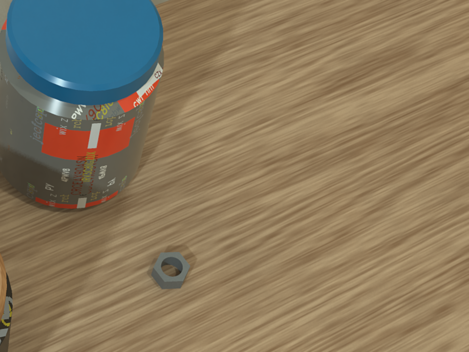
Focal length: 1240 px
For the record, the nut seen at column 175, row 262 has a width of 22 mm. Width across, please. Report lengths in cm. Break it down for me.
True span: about 2.2 cm (from the question)
Answer: 2.2 cm
